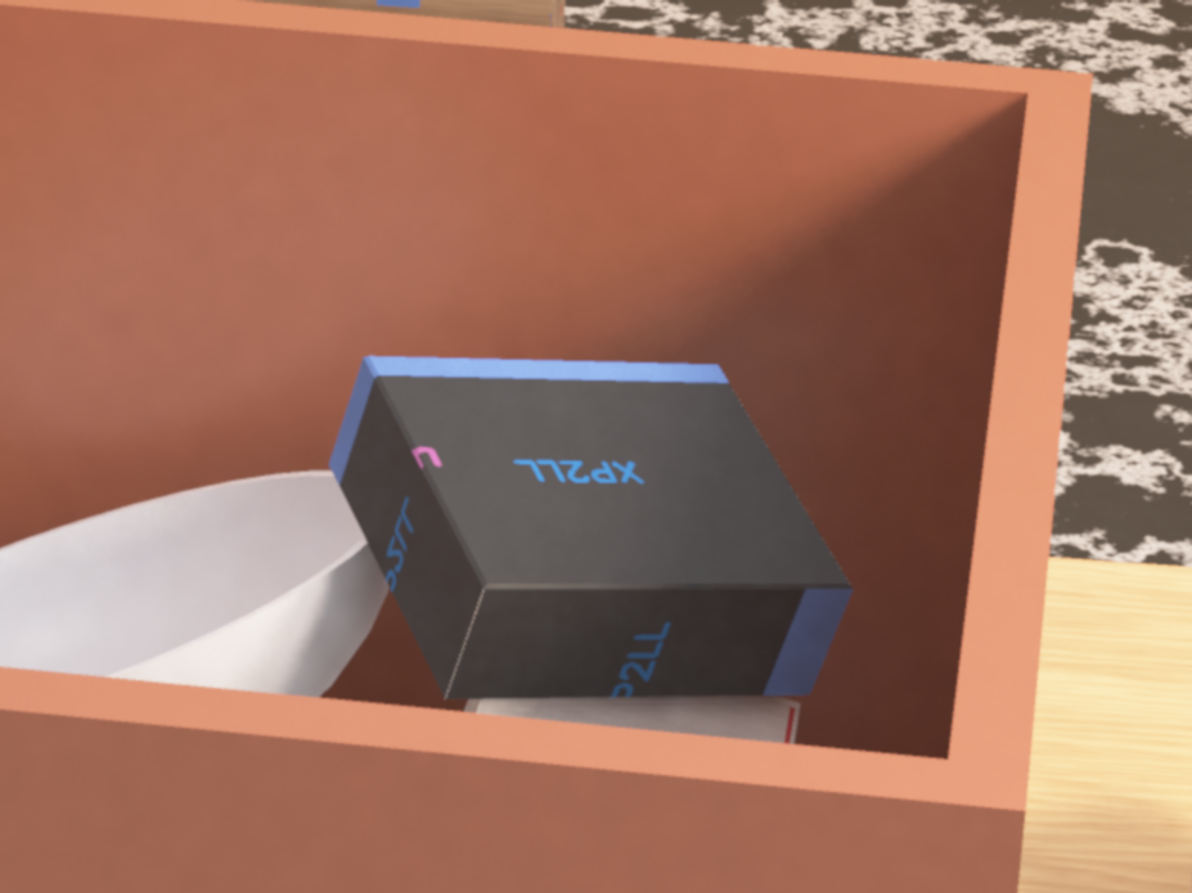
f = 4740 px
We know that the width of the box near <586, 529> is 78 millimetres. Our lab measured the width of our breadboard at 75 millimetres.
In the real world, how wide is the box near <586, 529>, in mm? The answer is 78 millimetres.
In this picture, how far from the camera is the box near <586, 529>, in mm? 792 millimetres from the camera.
